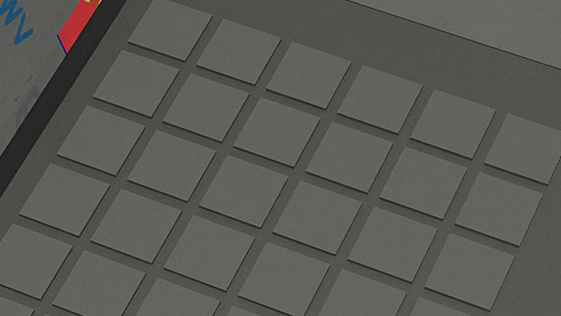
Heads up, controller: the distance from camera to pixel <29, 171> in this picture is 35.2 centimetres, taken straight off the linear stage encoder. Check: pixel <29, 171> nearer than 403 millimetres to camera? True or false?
true
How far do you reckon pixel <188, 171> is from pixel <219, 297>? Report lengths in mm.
26 millimetres
